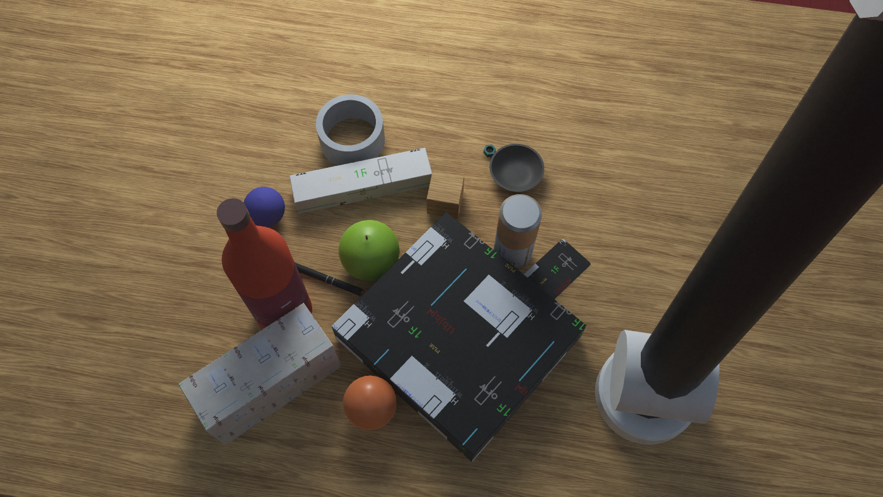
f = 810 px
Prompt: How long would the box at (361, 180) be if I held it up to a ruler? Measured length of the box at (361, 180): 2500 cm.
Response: Roughly 19.4 cm. The 2500 cm figure must have the wrong number or unit.

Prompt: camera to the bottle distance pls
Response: Approximately 88.8 cm.

